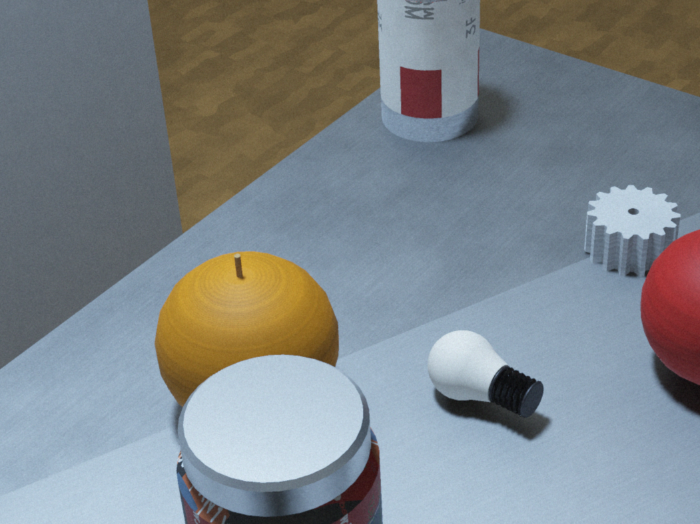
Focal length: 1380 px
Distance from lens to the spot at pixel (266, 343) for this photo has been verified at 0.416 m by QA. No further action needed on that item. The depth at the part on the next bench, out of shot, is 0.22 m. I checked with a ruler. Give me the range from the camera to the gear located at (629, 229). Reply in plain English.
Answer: Depth: 0.498 m.
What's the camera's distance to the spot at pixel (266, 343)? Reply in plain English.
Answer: The stated value is 0.416 m.
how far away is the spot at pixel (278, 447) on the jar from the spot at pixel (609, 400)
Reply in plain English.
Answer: 0.161 m
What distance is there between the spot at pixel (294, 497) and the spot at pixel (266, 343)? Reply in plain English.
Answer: I get 0.099 m.
